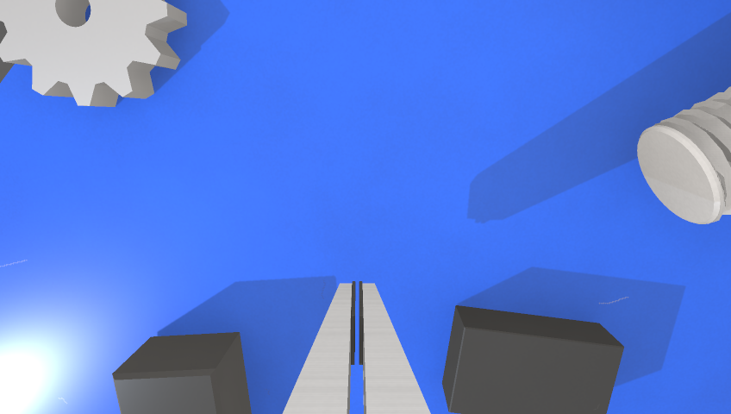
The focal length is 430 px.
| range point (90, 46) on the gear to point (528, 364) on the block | 0.141 m |
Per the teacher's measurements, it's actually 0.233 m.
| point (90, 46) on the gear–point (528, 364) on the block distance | 0.233 m |
